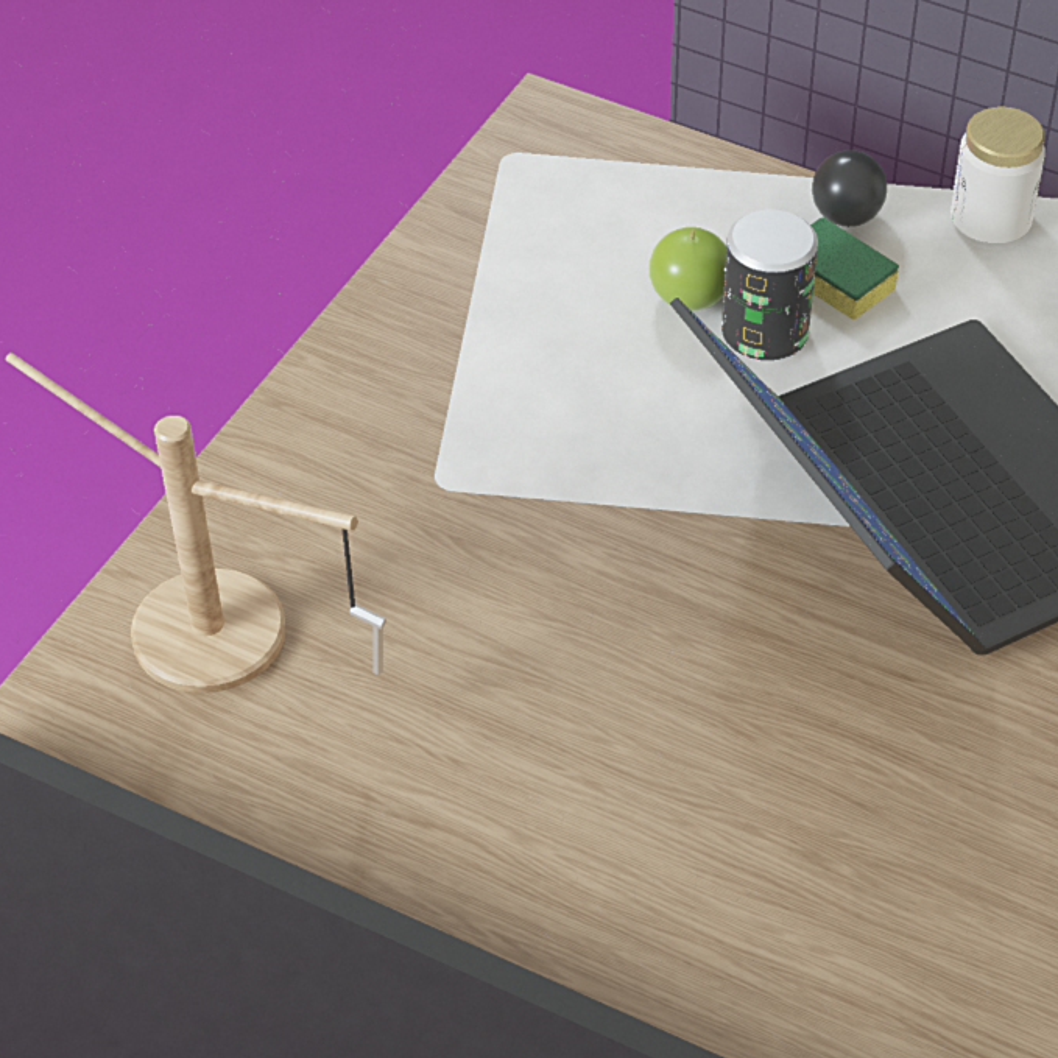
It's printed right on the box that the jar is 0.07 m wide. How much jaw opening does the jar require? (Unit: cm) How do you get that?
Physical size ≈ 7.0 cm (from the question)
Answer: 7.0 cm
